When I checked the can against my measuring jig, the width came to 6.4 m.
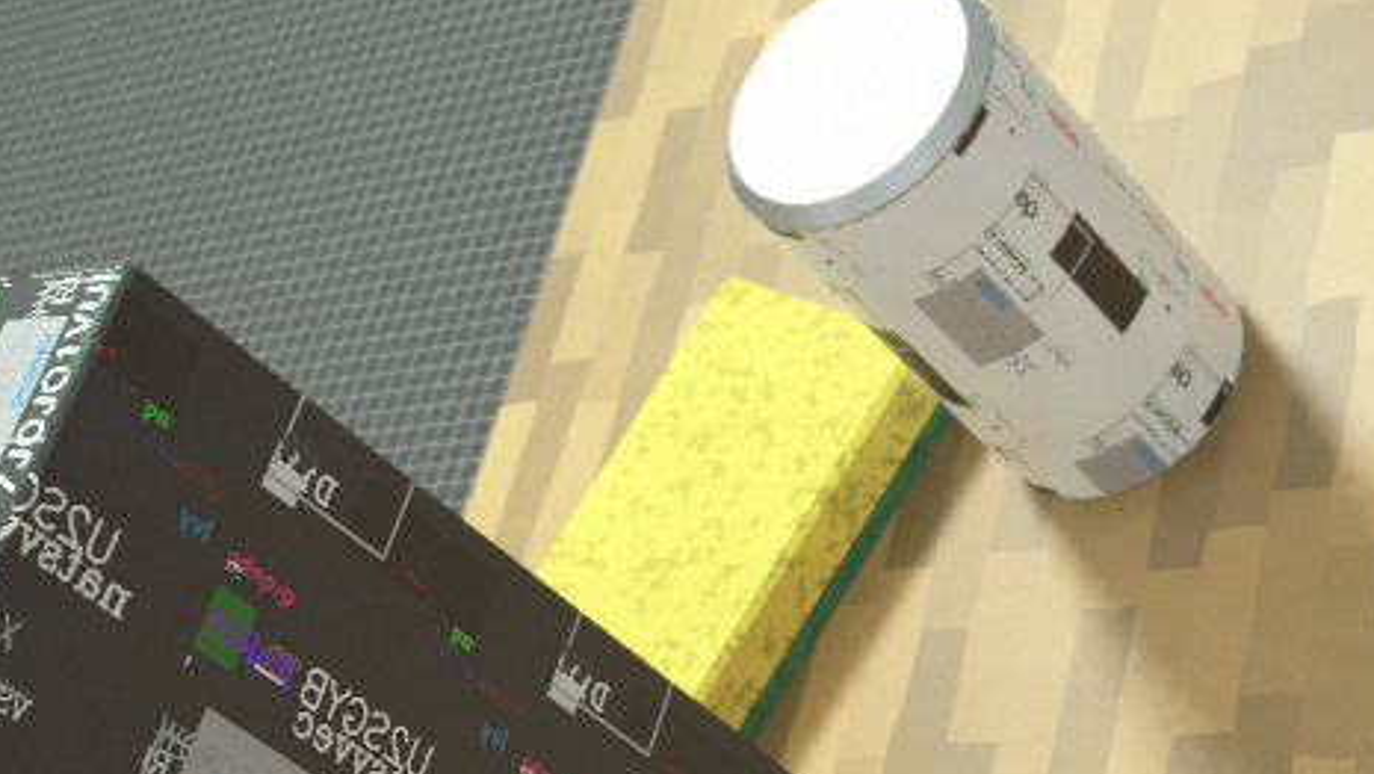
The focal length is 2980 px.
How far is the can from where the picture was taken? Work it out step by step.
6.4 m can't be right, so I'll go by the picture.
True span: about 6.4 cm
Edges: (883, 345), (1094, 134)
Span in pixels = sqrt((1094 - 883)^2 + (345 - 134)^2) = 298 px
Distance = focal length * true span / span in pixels = 2980 * 6.4 / 298 = 64.0 cm
